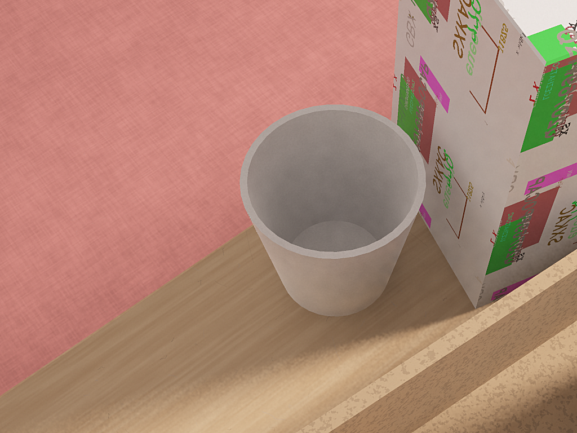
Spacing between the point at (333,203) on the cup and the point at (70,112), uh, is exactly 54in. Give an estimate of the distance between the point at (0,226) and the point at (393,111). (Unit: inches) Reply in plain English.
It comes to 50.9in.
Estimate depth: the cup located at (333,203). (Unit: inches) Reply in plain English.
16.6in.
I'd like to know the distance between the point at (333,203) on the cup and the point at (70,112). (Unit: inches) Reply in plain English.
You said it's 54in.
